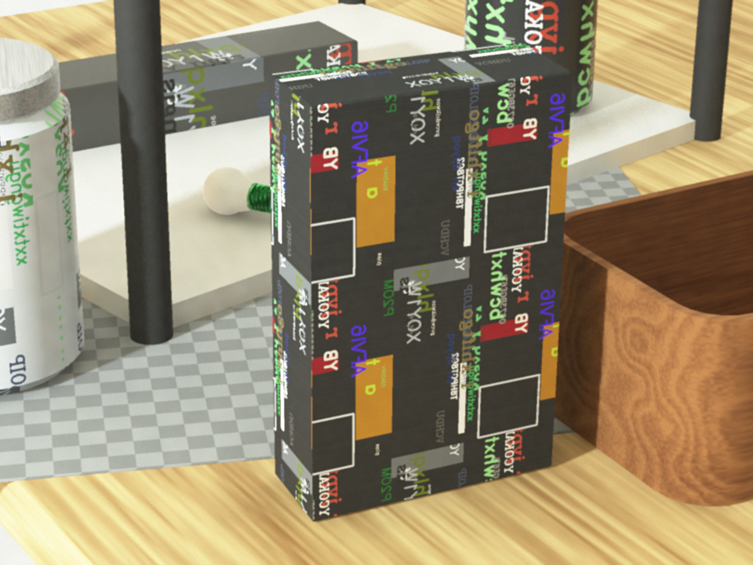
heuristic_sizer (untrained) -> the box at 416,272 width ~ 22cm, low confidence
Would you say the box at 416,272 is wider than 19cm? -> No.
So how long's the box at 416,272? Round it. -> The span of the box at 416,272 along its longest direction is 17cm.
